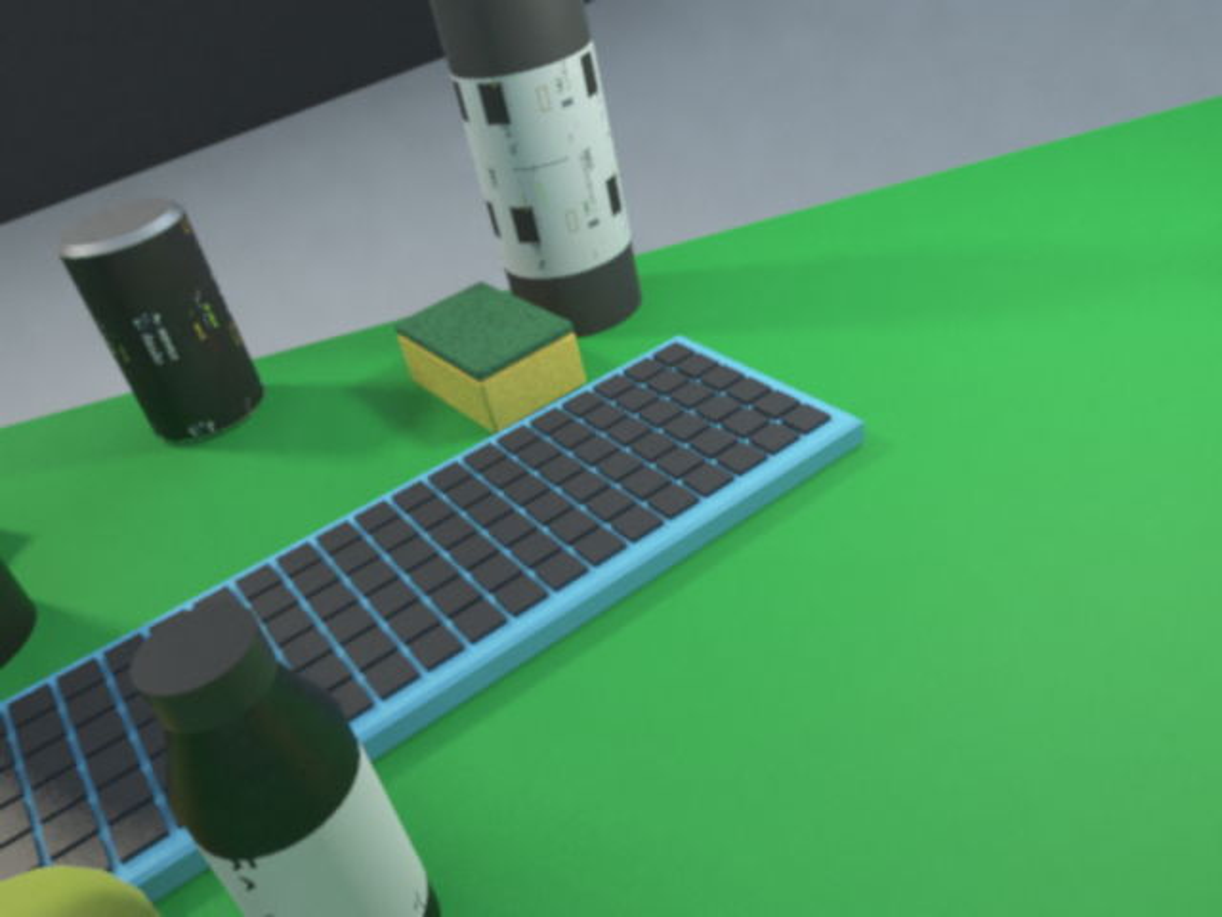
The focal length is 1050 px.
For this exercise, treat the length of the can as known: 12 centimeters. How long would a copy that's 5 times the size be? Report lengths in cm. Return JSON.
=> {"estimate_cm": 60}
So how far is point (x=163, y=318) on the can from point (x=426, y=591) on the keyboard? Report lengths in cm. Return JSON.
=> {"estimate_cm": 21.9}
